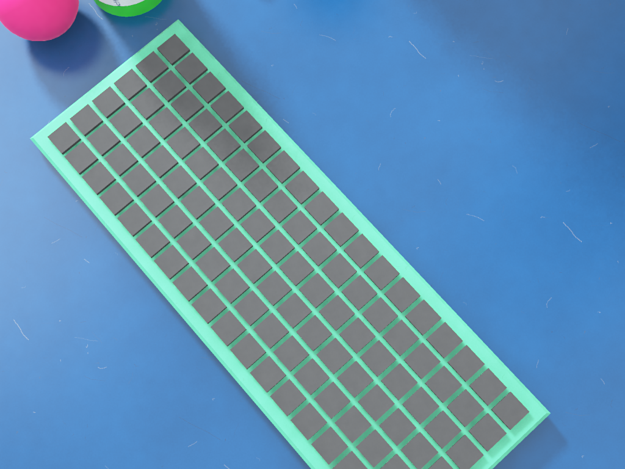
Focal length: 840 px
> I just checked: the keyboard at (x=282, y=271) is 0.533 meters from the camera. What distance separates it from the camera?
Relative to the camera, the keyboard at (x=282, y=271) sits at a depth of 0.533 meters.
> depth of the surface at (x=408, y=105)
Seen from the camera, the surface at (x=408, y=105) lies at a depth of 0.574 meters.
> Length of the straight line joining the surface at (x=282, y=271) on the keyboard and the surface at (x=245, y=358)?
Between the surface at (x=282, y=271) on the keyboard and the surface at (x=245, y=358), the distance is 0.059 meters.
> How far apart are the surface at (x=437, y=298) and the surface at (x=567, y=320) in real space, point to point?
The Euclidean distance from the surface at (x=437, y=298) to the surface at (x=567, y=320) measures 0.085 meters.
